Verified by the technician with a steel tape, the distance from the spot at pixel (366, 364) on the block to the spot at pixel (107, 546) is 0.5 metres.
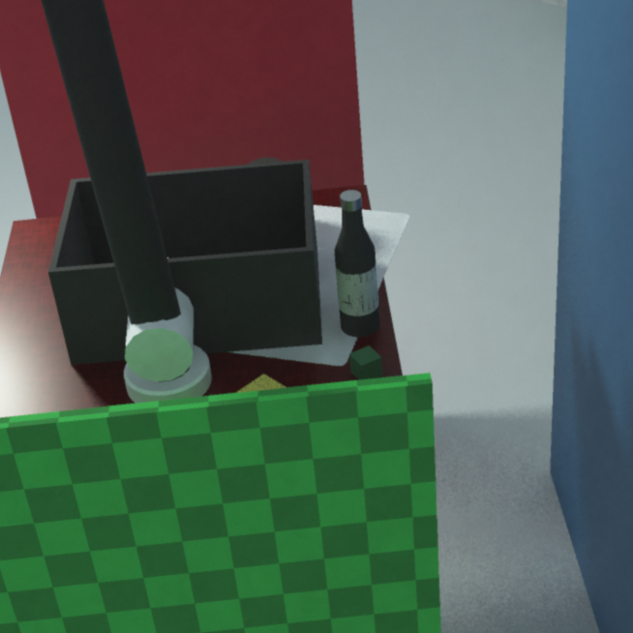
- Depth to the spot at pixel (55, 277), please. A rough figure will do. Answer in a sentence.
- That's 2.1 metres.
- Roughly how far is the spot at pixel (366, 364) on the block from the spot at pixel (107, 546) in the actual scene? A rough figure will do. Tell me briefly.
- 0.5 metres
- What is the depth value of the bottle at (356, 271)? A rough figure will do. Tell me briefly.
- 2.1 metres from the camera.
